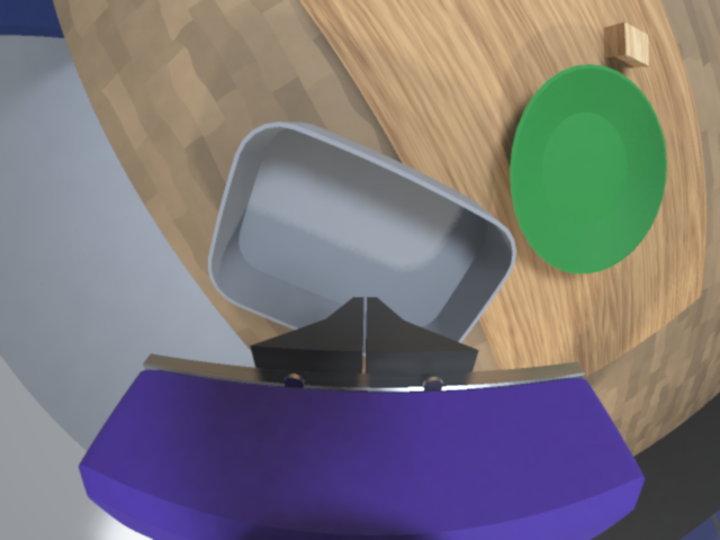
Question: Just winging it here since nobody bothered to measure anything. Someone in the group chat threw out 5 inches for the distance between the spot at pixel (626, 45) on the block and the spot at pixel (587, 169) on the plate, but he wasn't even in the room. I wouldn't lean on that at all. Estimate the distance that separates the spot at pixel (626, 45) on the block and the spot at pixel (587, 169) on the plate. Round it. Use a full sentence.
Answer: Measured point to point, the spot at pixel (626, 45) on the block and the spot at pixel (587, 169) on the plate are 4 inches apart.

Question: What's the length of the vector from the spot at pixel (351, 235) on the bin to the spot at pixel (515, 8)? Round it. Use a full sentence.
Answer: Between the spot at pixel (351, 235) on the bin and the spot at pixel (515, 8), the distance is 8 inches.

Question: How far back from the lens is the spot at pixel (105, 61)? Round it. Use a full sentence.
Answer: The distance between the lens and the spot at pixel (105, 61) is 7 inches.

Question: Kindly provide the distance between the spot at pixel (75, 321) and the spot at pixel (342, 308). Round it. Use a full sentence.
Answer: The Euclidean distance from the spot at pixel (75, 321) to the spot at pixel (342, 308) measures 83 inches.

